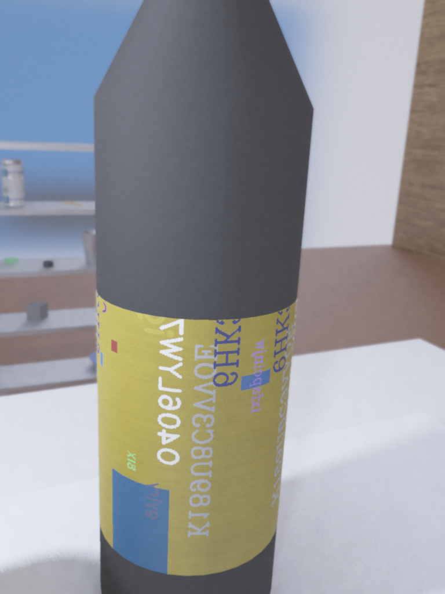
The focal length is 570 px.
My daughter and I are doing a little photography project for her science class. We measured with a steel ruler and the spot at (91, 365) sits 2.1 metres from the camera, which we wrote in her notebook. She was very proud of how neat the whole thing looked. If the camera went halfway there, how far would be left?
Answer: 1.05 metres
